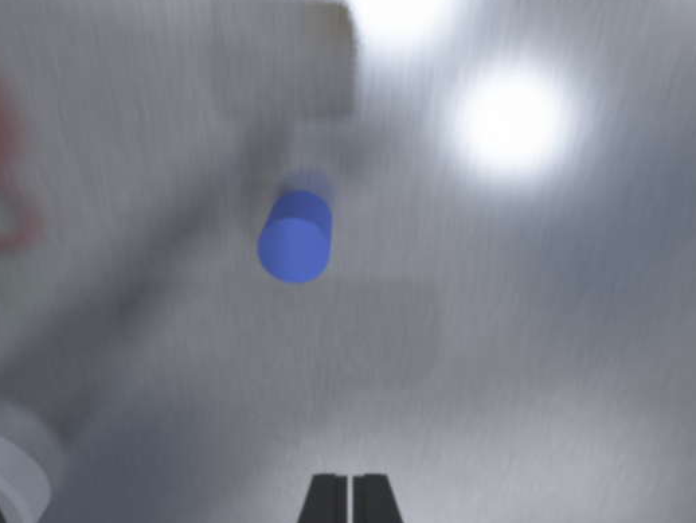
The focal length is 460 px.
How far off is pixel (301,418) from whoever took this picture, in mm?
About 238 mm.

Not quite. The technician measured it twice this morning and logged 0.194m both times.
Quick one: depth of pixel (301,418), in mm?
It's 194 mm.

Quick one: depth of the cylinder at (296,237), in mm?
That's 129 mm.

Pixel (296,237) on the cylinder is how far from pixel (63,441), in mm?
157 mm

